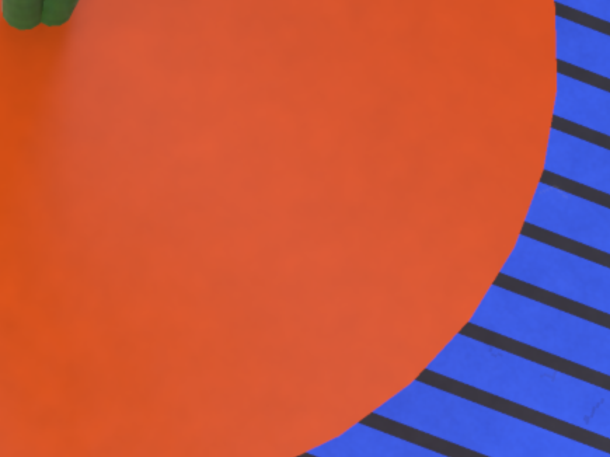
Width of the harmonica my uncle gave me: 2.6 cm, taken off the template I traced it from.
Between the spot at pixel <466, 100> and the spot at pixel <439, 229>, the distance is 1.4 cm.
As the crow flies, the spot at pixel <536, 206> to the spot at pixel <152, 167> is 11.6 cm.
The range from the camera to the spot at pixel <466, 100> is 25 cm.
